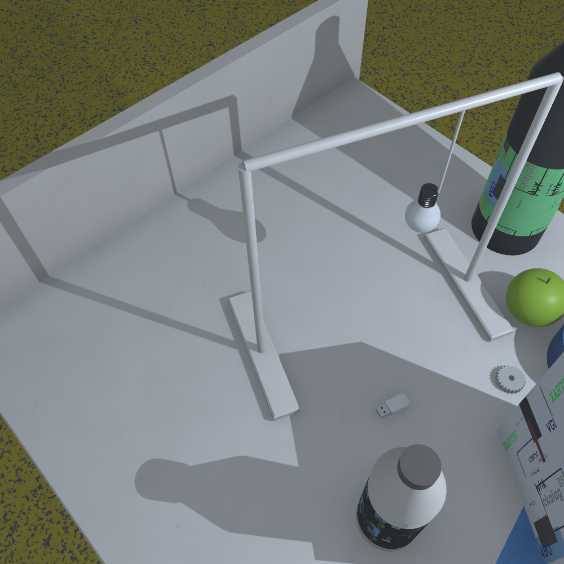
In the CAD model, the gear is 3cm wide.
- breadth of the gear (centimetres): 3
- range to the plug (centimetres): 63.3
